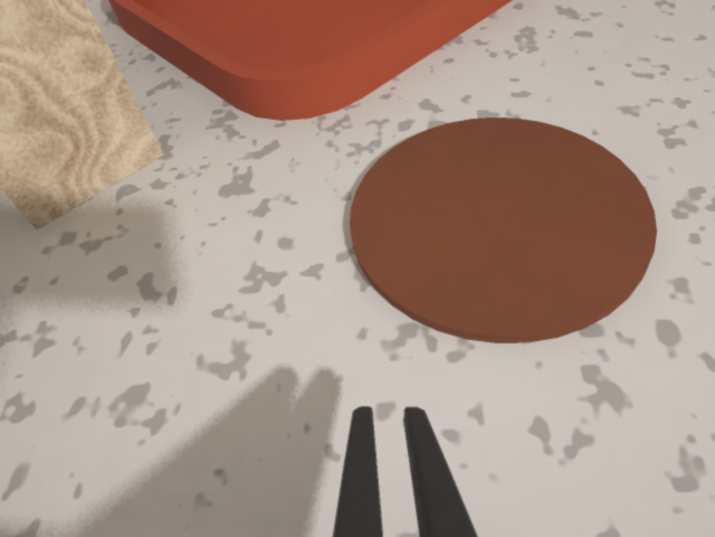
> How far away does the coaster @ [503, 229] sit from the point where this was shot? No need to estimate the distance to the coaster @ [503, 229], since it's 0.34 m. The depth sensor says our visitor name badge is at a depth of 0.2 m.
0.34 m
